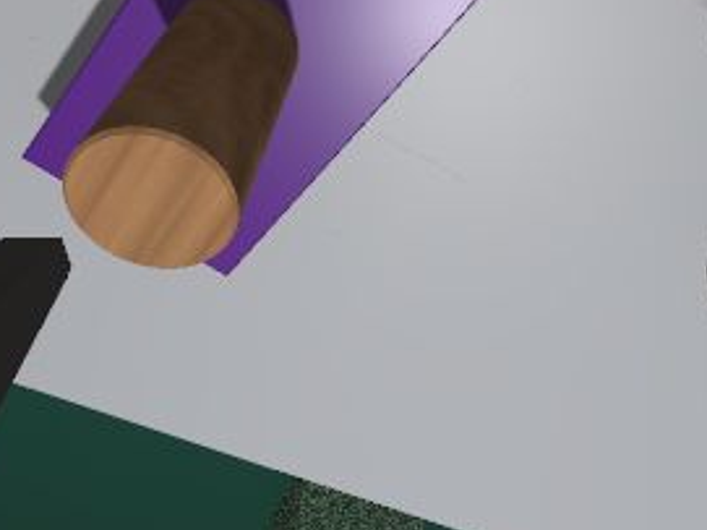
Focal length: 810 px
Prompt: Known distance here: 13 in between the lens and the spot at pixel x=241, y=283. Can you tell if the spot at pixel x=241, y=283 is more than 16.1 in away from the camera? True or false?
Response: false

